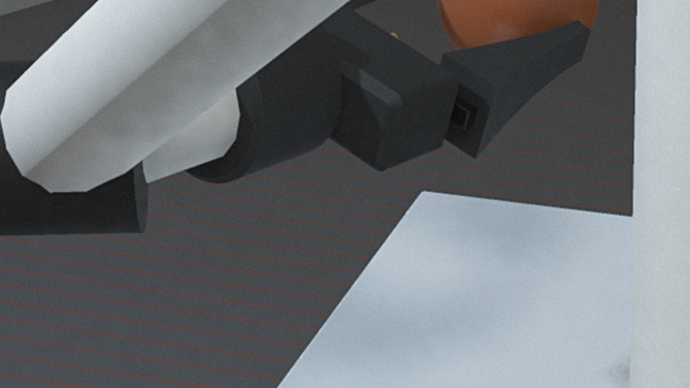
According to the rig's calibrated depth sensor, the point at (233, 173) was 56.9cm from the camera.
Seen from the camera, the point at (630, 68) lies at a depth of 265.4cm.
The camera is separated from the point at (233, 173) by 56.9cm.
